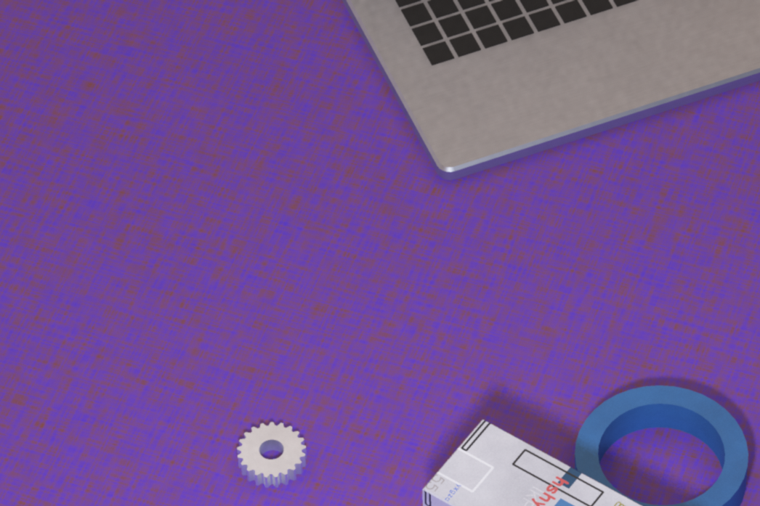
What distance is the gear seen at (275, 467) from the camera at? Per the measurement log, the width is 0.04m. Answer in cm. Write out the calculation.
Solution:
True size ≈ 4.0 cm (your figure)
Edges: (237, 457), (305, 452)
Apparent size = sqrt((305 - 237)^2 + (457 - 452)^2) = 68 px
Focal length ≈ 3800 px
Depth = focal length * true size / apparent size = 3800 * 4.0 / 68 = 223.5 cm
